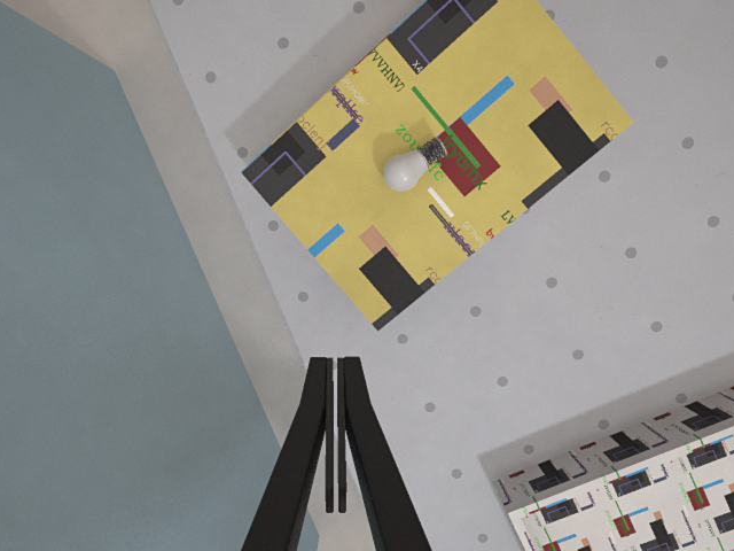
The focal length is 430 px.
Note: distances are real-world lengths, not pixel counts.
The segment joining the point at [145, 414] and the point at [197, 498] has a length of 0.159 m.
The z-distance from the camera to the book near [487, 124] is 0.279 m.
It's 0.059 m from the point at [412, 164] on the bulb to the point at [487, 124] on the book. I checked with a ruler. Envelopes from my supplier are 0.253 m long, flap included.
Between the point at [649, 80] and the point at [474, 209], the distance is 0.154 m.
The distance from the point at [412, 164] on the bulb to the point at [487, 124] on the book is 0.059 m.
